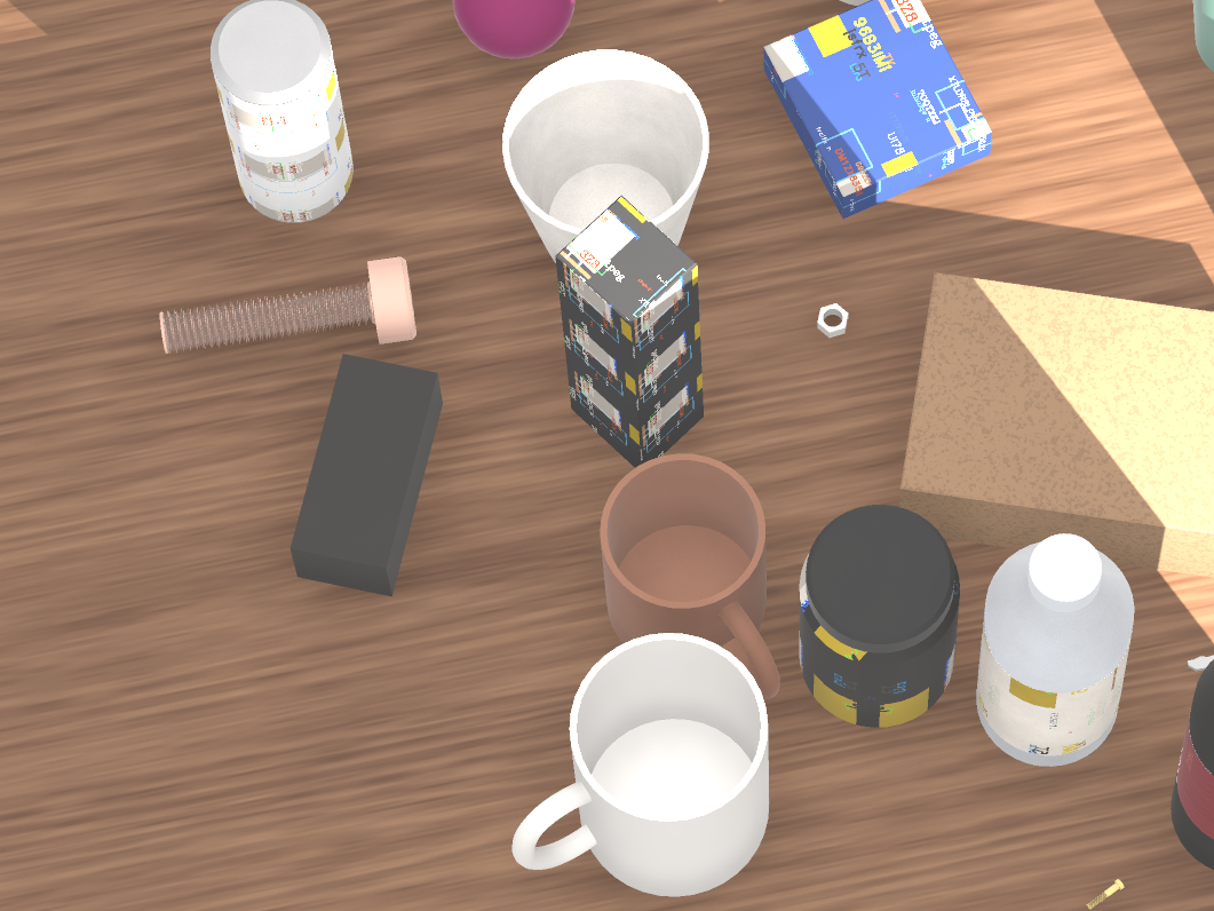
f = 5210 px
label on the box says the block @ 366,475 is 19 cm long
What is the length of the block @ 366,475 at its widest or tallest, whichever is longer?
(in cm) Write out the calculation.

Actual span ≈ 19.0 cm (given)
There's nothing to calculate: the length is 19.0 cm.
